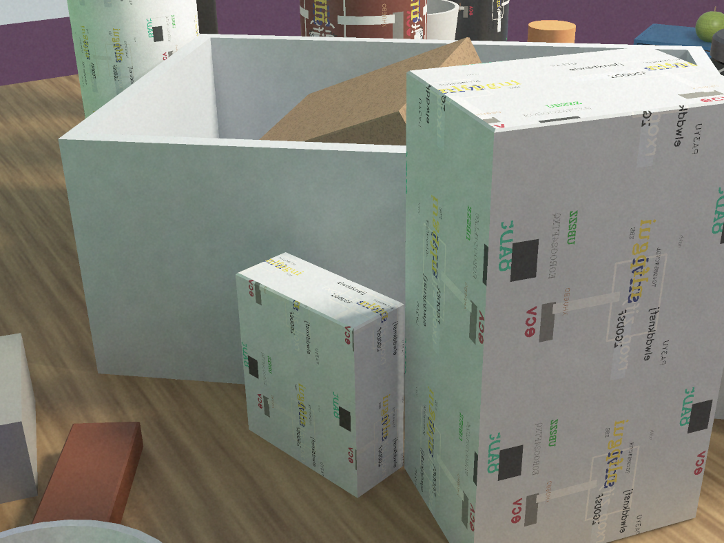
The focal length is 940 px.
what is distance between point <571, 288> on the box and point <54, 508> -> approx. 208 millimeters
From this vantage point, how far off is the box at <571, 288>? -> approx. 293 millimeters
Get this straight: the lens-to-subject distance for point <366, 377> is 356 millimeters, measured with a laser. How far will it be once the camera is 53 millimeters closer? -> 303 millimeters
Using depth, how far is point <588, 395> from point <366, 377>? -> approx. 85 millimeters
